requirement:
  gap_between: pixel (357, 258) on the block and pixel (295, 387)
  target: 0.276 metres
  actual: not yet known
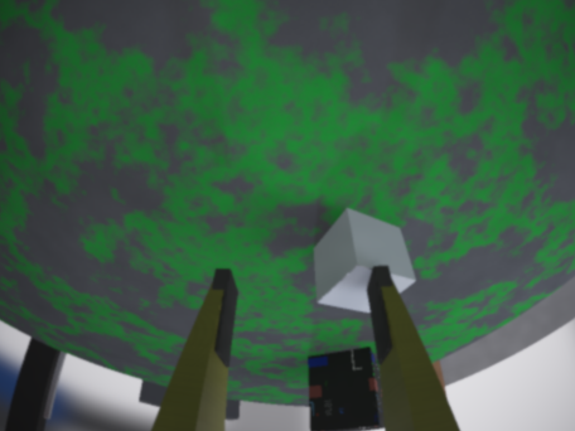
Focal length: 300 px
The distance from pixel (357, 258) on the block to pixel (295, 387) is 0.431 metres.
